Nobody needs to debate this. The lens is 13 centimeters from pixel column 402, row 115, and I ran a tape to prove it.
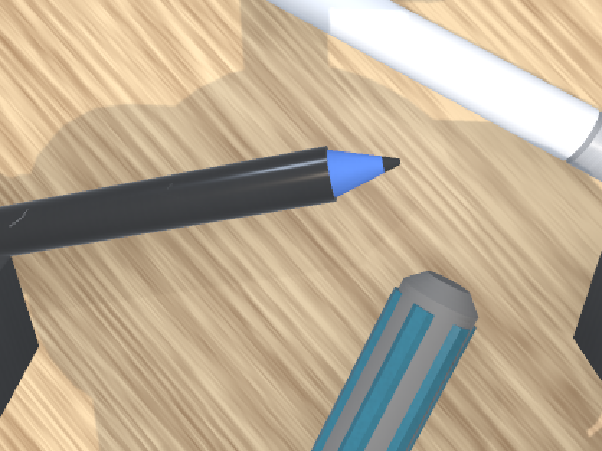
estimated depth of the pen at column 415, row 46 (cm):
11.6
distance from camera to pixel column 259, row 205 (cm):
12.5
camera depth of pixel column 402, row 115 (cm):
13
